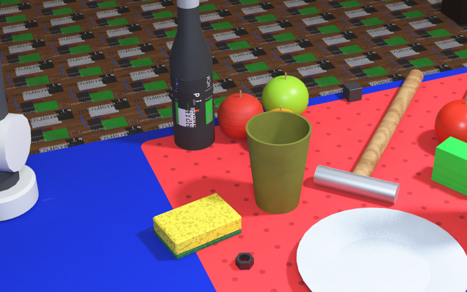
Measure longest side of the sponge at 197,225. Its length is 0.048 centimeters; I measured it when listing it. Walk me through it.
0.048 centimeters can't be right, so I'll go by the picture.
Depth ≈ 99.9 cm
Endpoints: (160, 240), (233, 209)
Apparent span = sqrt((233 - 160)^2 + (240 - 209)^2) = 79 px
Focal length ≈ 810 px
Physical span = depth * apparent span / focal length = 99.9 * 79 / 810 = 9.7 cm
